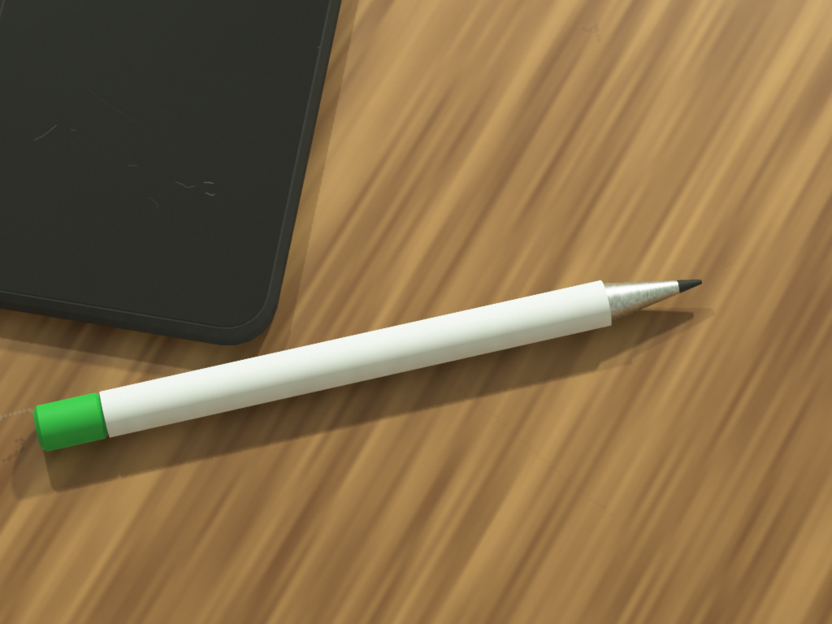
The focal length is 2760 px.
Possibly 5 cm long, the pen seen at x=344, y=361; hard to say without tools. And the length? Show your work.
Depth ≈ 59.4 cm
Edge pixels: (36, 429), (701, 282)
Size in the image = √((701 - 36)² + (429 - 282)²) = 681 px
Physical size = depth × size in the image / focal length = 59.4 × 681 / 2760 = 14.7 cm
